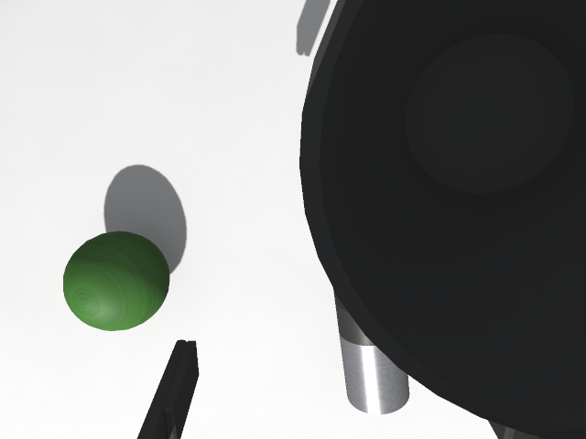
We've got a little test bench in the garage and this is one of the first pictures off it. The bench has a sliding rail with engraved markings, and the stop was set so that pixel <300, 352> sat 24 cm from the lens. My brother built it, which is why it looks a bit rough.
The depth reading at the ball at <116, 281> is 20 cm.
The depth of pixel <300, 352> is 24 cm.
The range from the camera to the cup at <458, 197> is 18 cm.
